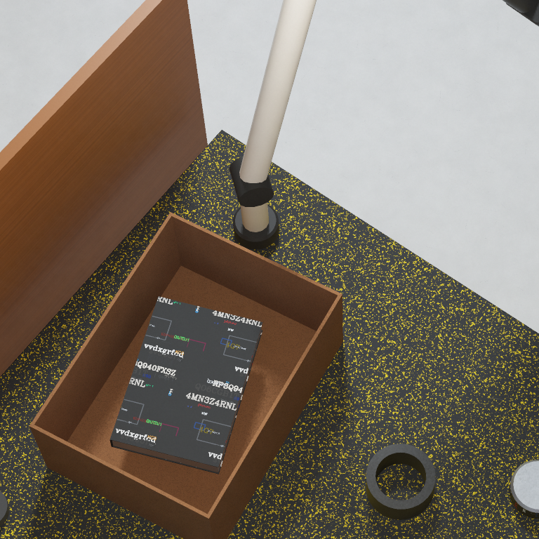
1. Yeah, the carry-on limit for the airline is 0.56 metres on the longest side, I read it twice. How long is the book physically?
about 0.25 metres
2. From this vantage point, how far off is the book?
about 2.68 metres
